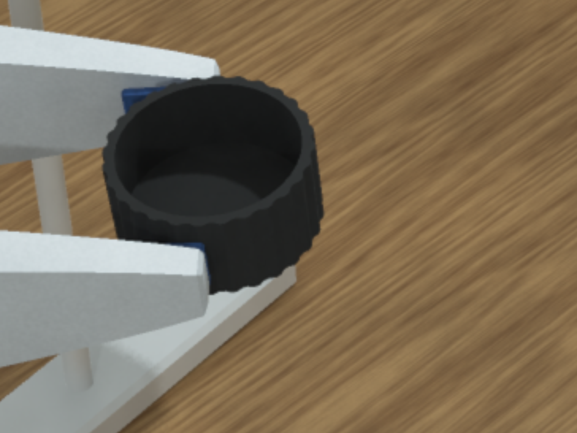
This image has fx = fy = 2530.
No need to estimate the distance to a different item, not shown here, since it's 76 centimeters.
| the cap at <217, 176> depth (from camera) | 44.2 centimeters |
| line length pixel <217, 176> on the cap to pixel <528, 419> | 29.5 centimeters |
